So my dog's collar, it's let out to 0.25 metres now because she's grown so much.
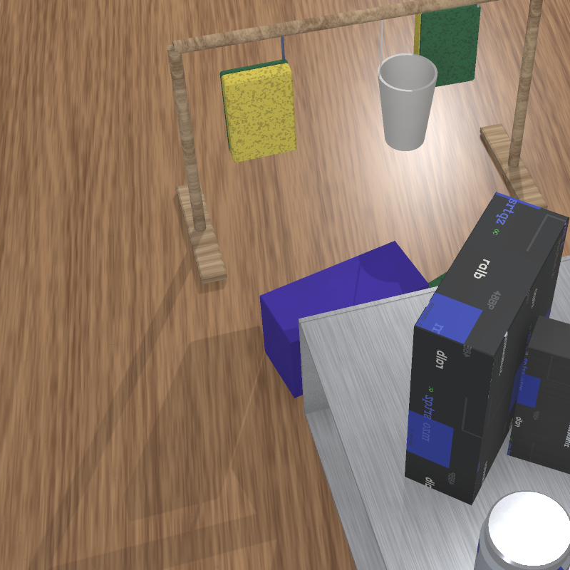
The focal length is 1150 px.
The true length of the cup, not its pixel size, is 0.11 metres.
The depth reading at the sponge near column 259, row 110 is 1.24 metres.
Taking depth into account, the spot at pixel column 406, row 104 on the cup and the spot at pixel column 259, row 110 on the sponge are 0.16 metres apart.
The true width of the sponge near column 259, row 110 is 0.08 metres.
